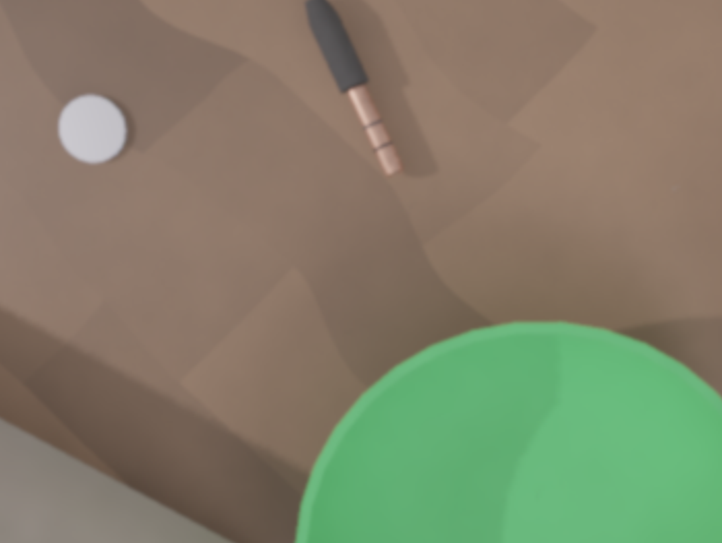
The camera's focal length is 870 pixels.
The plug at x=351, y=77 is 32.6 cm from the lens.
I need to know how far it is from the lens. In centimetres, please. 32.6 cm
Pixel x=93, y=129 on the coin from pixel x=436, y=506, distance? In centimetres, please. ~19.8 cm
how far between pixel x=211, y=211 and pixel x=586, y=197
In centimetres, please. ~14.6 cm
